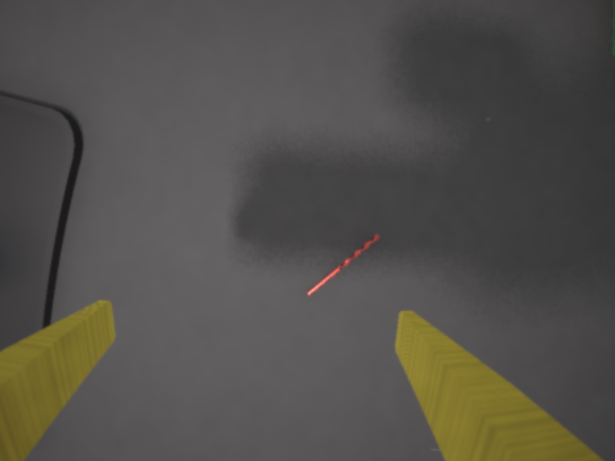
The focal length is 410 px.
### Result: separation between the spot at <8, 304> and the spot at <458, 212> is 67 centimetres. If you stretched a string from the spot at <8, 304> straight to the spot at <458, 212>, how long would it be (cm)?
67 centimetres.

